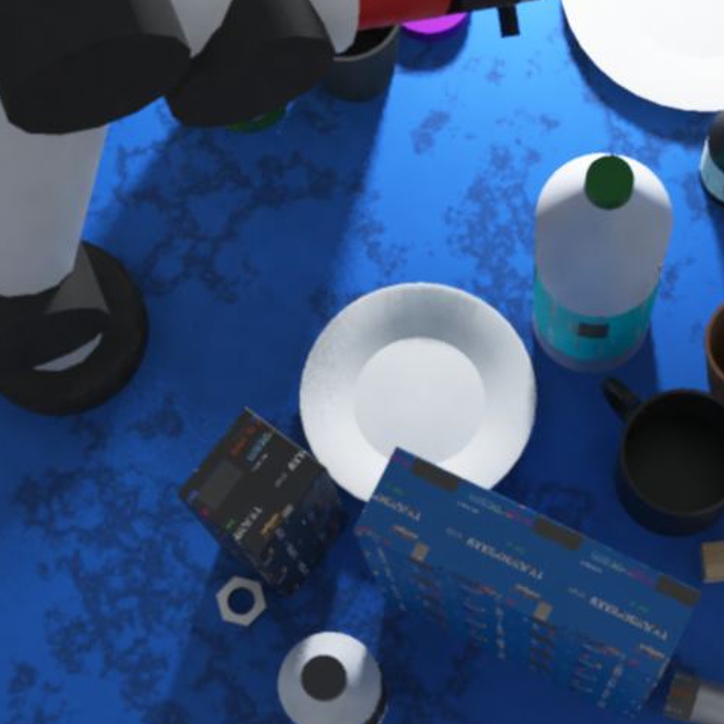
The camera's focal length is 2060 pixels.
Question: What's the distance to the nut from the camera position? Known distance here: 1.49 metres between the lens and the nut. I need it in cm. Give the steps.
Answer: Depth = 149.0 cm (given)
So the depth is 149.0 cm.
